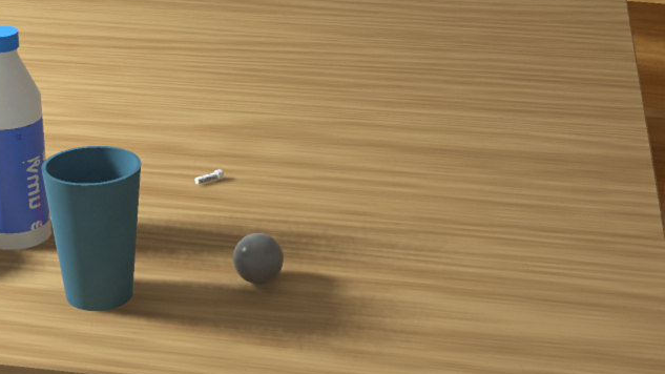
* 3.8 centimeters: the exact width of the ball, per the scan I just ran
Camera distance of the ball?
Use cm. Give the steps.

Physical span ≈ 3.8 cm, as given
Edges: (233, 258), (283, 258)
Span in the image = 283 - 233 = 50 px
Focal length ≈ 1350 px
Distance = focal length × physical span / span in the image = 1350 × 3.8 / 50 = 102.6 cm
